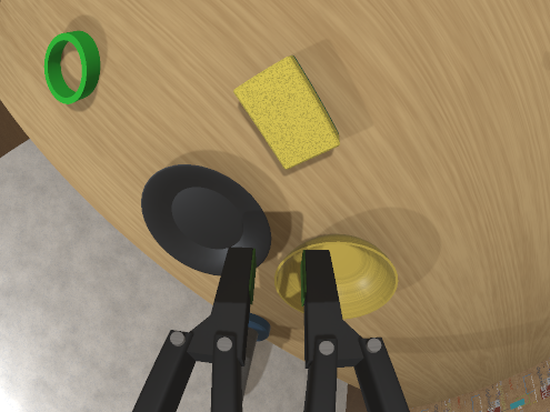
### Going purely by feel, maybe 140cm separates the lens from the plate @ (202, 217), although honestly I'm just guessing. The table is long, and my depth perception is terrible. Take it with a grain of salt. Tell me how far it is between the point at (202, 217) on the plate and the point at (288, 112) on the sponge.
18.8cm

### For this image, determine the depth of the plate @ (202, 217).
34cm

